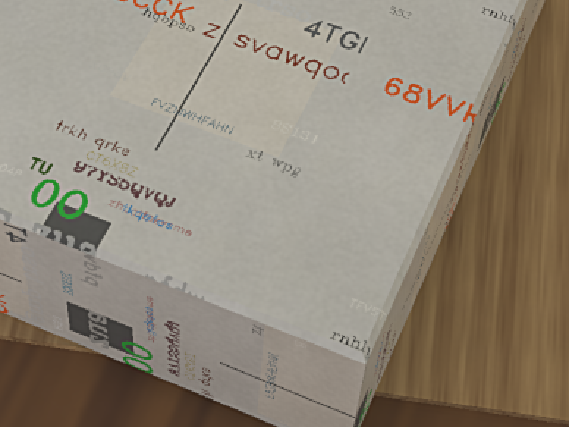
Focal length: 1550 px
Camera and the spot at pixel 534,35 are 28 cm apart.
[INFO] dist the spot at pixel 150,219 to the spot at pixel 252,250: 1.5 cm.
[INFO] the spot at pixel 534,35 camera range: 28 cm.
